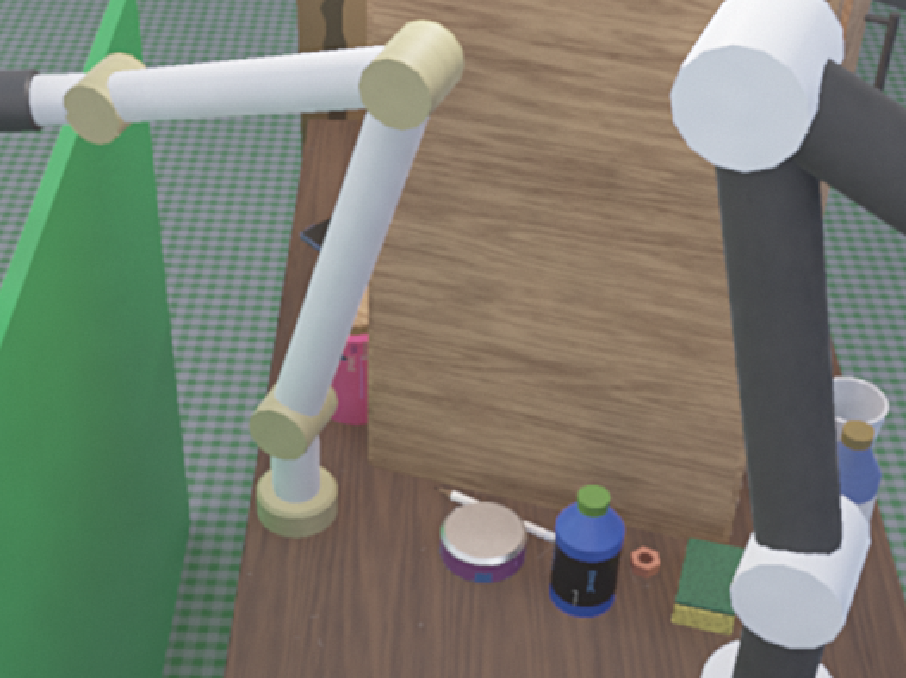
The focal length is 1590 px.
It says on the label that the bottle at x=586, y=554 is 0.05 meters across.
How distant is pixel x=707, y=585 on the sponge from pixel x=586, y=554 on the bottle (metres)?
0.11

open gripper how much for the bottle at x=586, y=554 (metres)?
0.05

